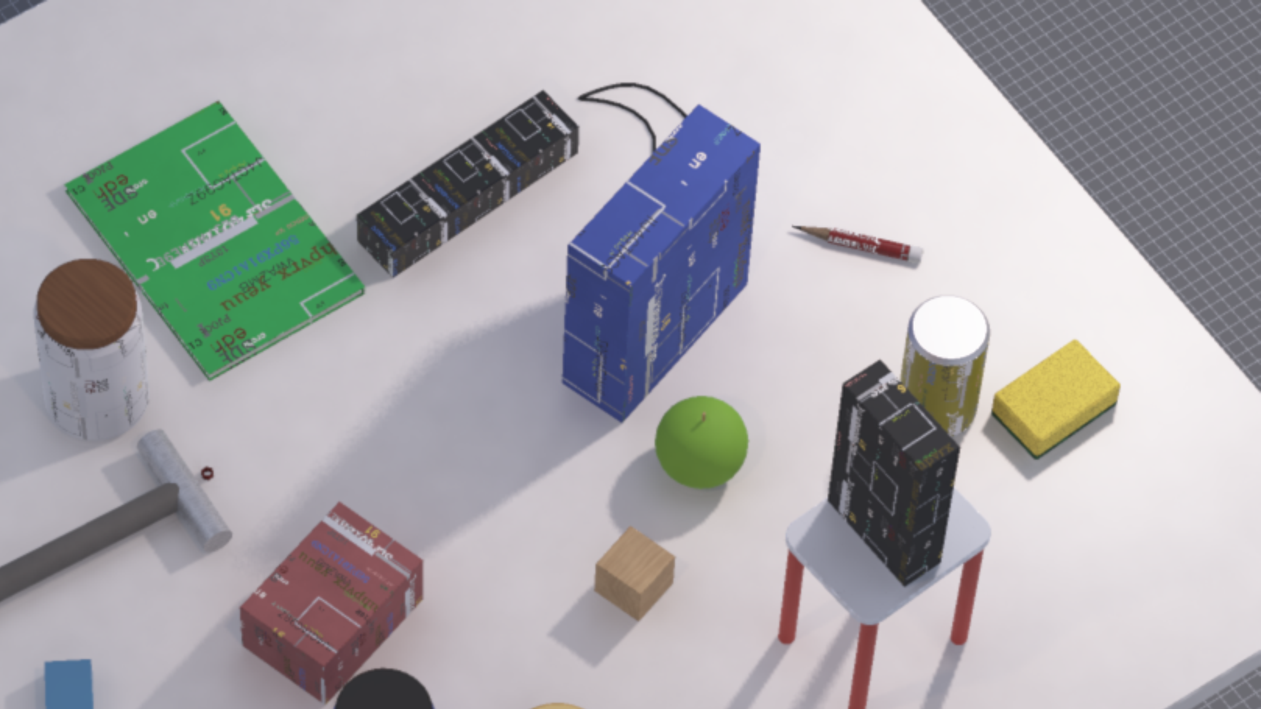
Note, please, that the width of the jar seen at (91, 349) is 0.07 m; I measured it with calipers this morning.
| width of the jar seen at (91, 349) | 0.07 m |
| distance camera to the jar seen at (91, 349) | 3.46 m |
